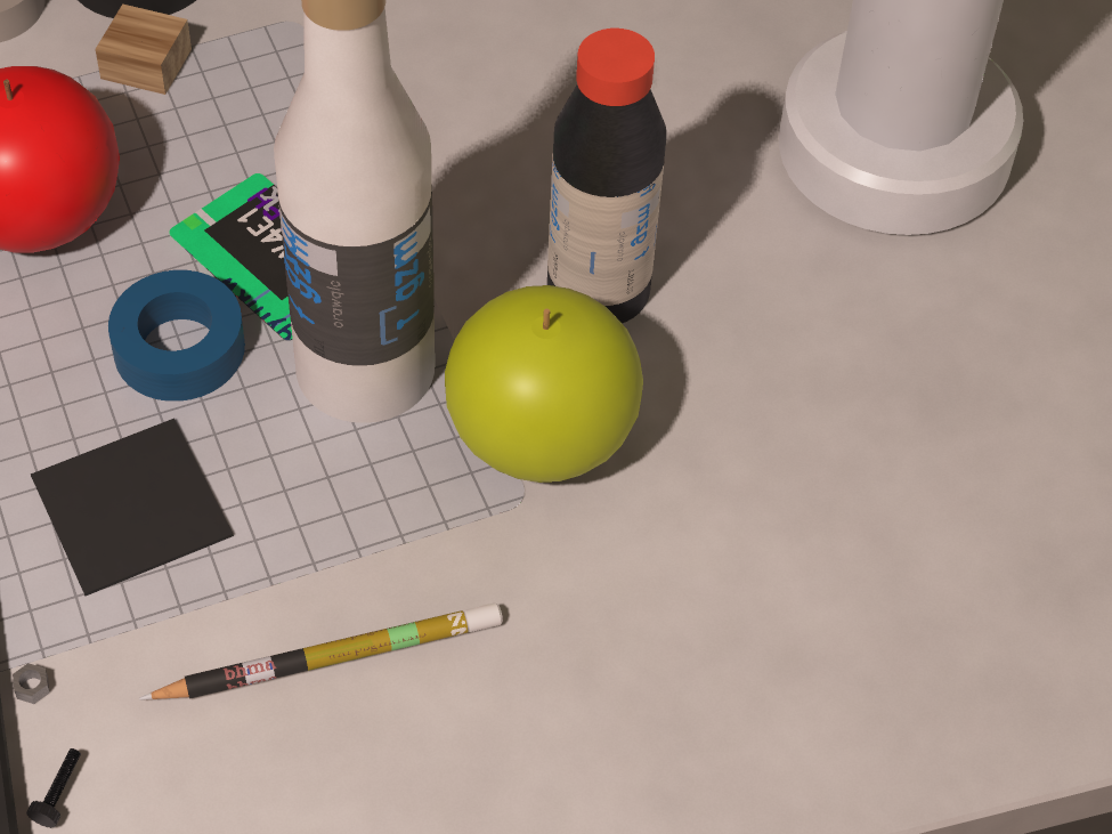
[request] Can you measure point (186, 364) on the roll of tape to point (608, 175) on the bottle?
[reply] About 19.5 centimetres apart.
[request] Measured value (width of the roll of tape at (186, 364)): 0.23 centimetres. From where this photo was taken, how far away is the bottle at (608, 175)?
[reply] Around 87.9 centimetres.
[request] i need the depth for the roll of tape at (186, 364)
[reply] 92.6 centimetres.
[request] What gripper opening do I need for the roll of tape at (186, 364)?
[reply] 0.23 centimetres can't be right. It looks like about 5.6 centimetres.
